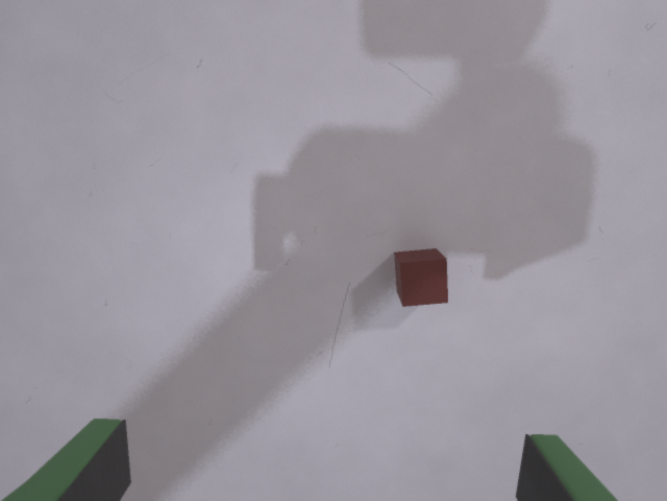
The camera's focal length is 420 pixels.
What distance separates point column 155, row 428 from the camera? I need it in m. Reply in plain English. Depth: 0.214 m.
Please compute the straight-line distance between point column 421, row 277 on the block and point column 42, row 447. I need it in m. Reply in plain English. Around 0.214 m, point to point.
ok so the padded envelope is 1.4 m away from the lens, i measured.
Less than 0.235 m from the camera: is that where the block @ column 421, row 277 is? yes
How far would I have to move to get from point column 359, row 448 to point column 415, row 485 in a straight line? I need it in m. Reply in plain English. Around 0.037 m.
